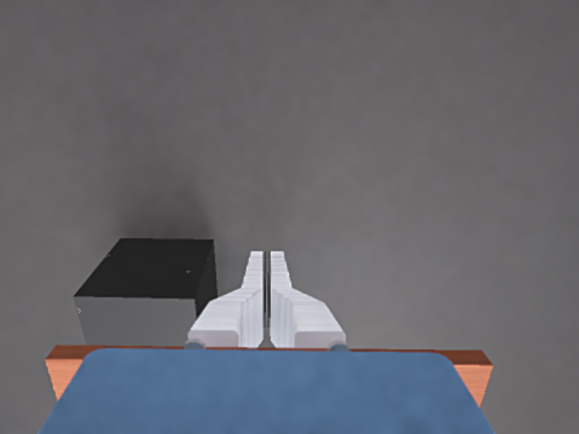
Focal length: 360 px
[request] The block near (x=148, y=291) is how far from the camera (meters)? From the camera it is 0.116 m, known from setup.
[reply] 0.116 m.
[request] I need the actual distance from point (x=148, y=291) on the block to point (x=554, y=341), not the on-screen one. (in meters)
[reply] ~0.181 m.
